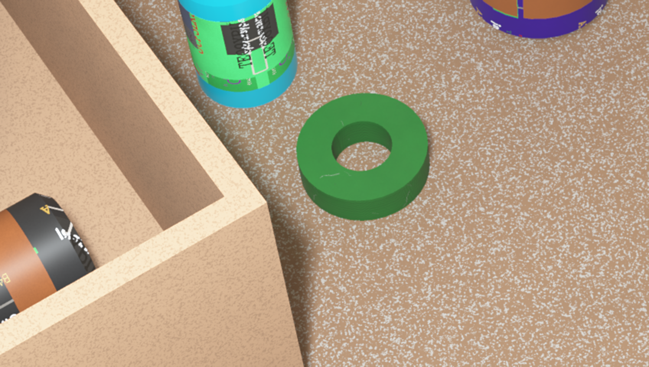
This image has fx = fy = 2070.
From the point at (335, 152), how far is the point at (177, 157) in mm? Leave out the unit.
174
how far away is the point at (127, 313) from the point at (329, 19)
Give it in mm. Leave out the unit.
321
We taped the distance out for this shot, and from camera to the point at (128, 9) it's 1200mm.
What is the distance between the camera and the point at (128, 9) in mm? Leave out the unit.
1200
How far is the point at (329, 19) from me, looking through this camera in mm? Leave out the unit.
1180
